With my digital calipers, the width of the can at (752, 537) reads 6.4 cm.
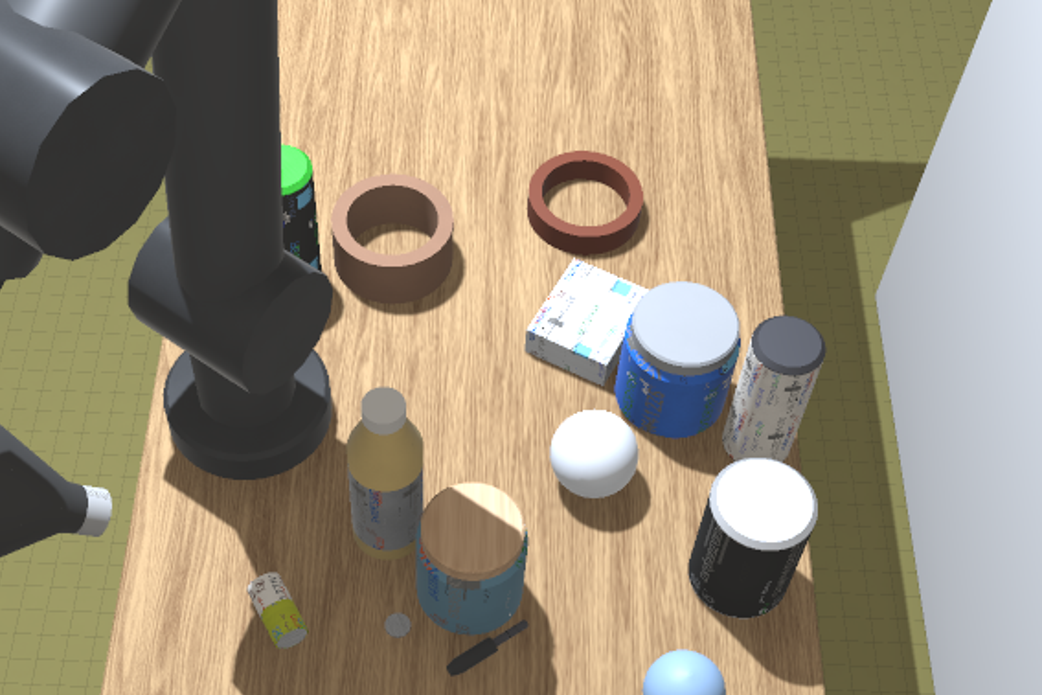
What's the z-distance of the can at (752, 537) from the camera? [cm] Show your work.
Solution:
True size = 6.4 cm (as stated)
Edges: (700, 521), (801, 554)
Size in the image = sqrt((801 - 700)^2 + (554 - 521)^2) = 106 px
Focal length: about 1510 px
Distance = focal length * true size / size in the image = 1510 * 6.4 / 106 = 91.2 cm
